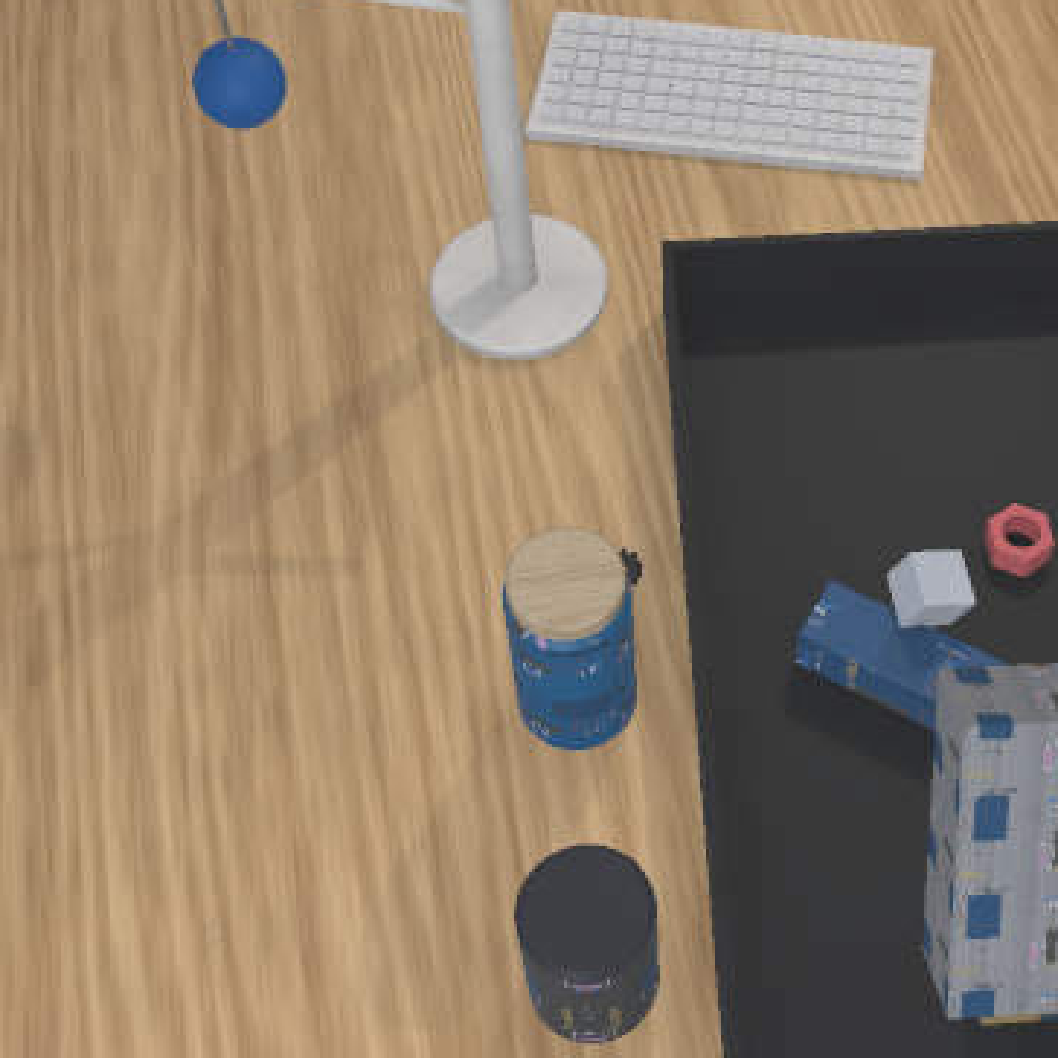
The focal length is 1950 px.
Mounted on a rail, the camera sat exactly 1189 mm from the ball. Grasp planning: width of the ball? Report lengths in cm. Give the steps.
Distance = 118.9 cm (your figure)
Opposite edges: (193, 84), (286, 84)
Size in pixels = 286 − 193 = 93 px
Real size = distance × size in pixels ÷ focal length = 118.9 × 93 ÷ 1950 = 5.7 cm
